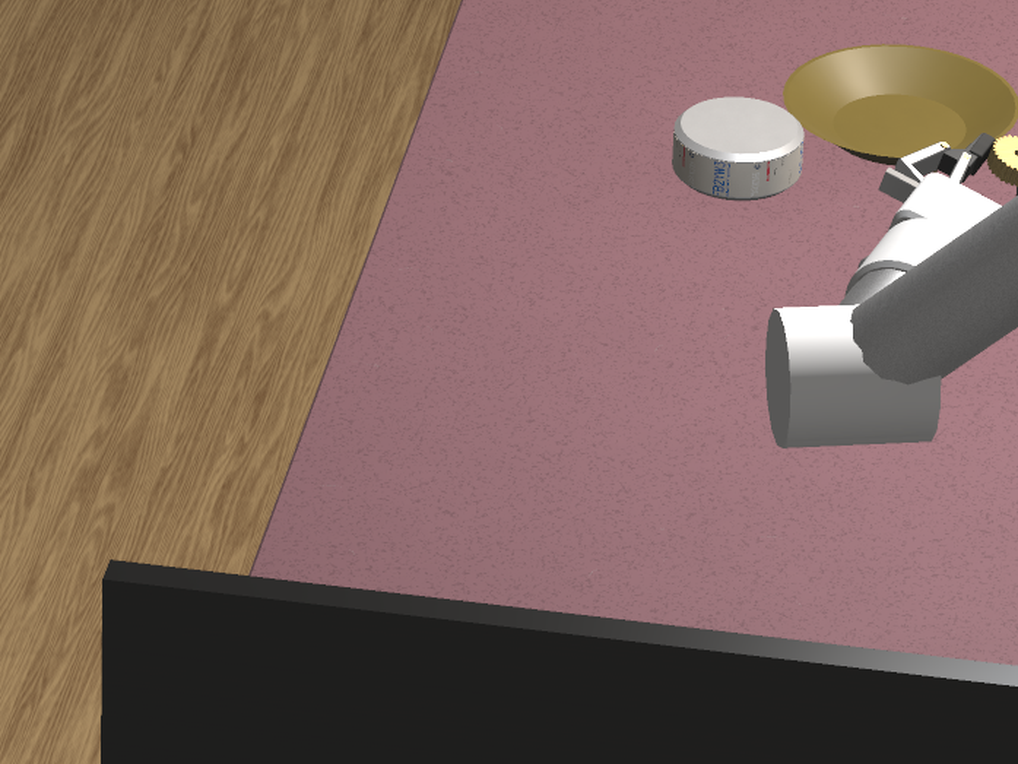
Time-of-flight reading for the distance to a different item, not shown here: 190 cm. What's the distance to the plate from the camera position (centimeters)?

476 cm

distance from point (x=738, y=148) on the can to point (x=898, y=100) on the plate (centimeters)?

17 cm

